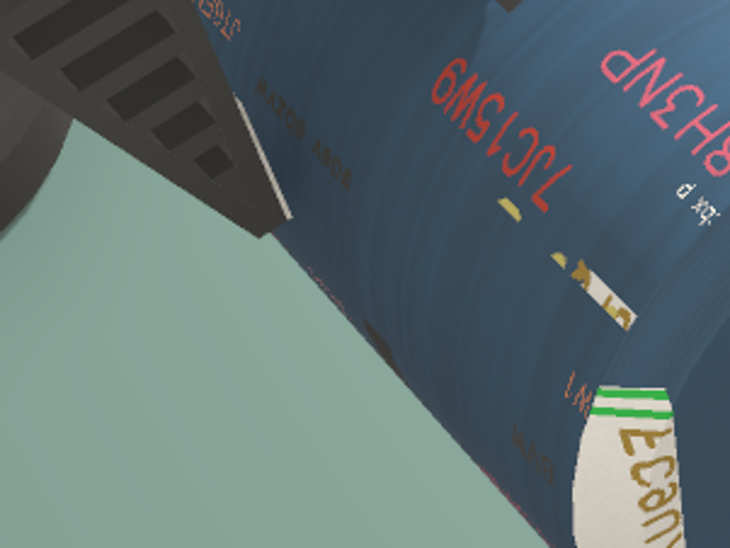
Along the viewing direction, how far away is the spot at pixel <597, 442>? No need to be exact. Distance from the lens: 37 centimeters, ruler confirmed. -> 37 centimeters
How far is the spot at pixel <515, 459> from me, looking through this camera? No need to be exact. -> 39 centimeters
